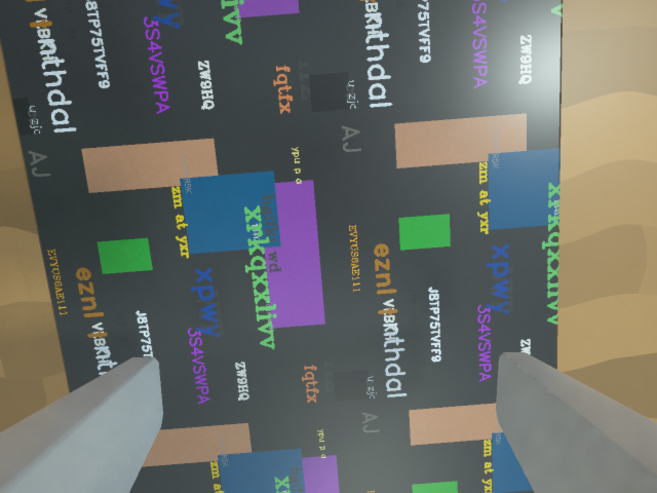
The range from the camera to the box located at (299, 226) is 12.5 centimetres.
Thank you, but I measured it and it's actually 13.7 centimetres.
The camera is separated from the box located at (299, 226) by 13.7 centimetres.
